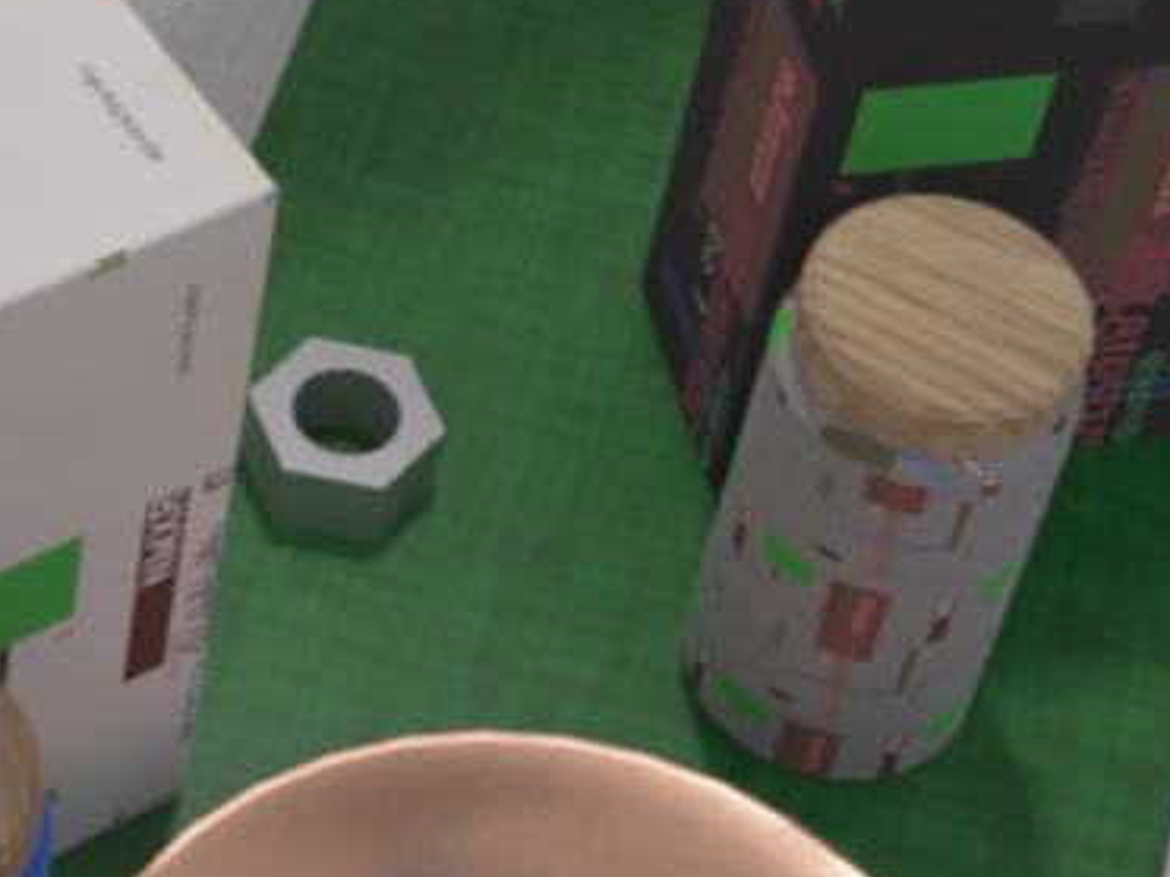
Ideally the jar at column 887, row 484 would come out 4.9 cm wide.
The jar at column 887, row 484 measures 6.2 cm across.
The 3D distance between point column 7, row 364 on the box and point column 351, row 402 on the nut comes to 23.1 cm.
